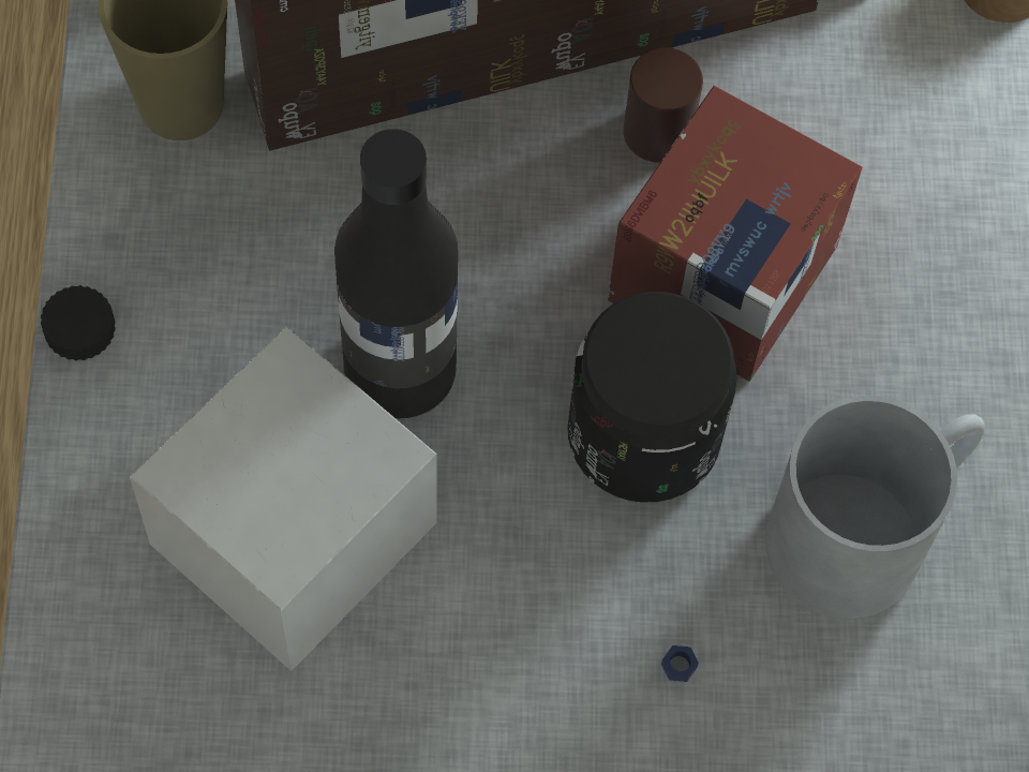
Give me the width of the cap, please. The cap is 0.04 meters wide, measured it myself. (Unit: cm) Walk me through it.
Actual size ~ 4.0 cm (from the question)
So the width is 4.0 cm.
